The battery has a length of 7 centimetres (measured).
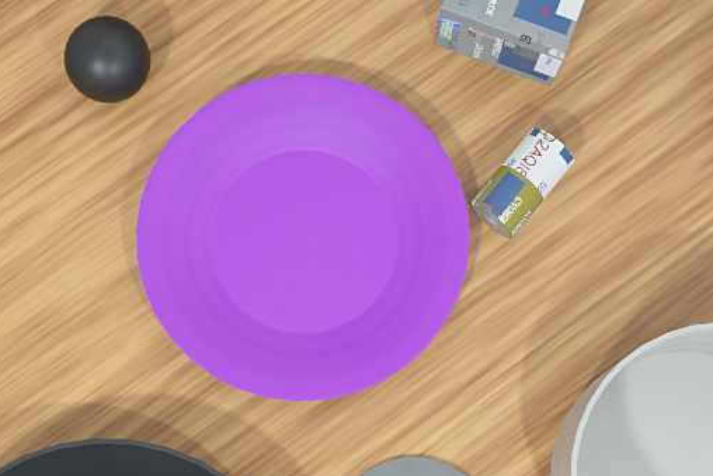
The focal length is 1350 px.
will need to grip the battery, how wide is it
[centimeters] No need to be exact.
3
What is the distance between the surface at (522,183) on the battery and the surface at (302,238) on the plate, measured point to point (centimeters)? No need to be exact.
15
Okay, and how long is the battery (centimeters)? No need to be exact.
7
